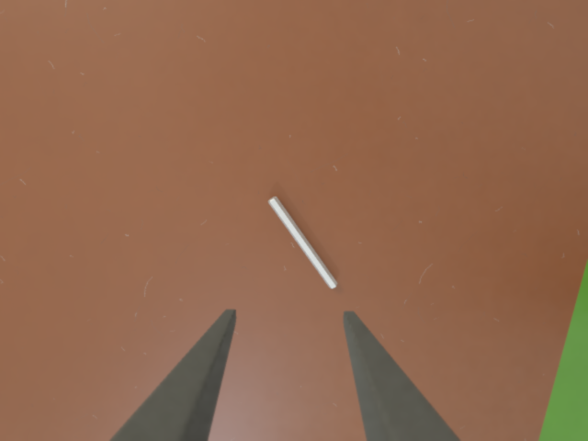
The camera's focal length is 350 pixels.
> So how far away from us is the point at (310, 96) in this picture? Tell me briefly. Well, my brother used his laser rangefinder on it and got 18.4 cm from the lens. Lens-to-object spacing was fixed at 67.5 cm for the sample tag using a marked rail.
Based on your figure, 18.4 cm.
